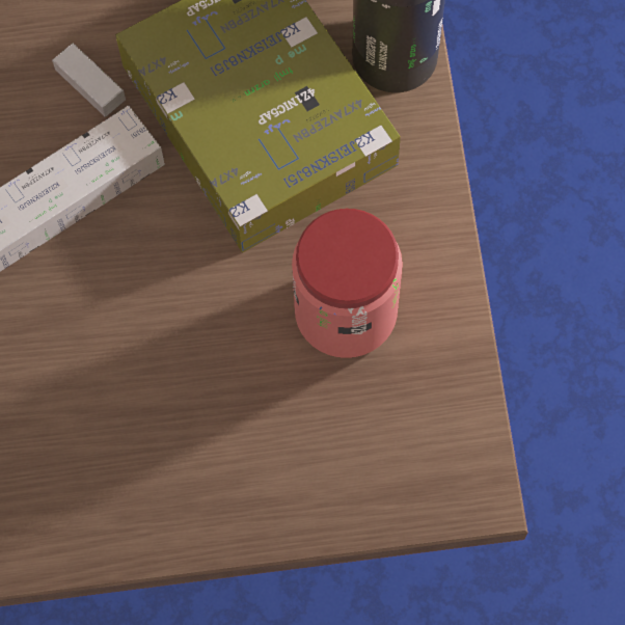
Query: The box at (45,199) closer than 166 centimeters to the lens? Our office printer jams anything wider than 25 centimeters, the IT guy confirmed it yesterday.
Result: Yes
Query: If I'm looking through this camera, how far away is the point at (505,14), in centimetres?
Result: Around 247 centimeters
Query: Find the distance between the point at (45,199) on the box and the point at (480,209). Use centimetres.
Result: Around 106 centimeters
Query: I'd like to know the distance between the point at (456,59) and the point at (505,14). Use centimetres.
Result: Around 11 centimeters
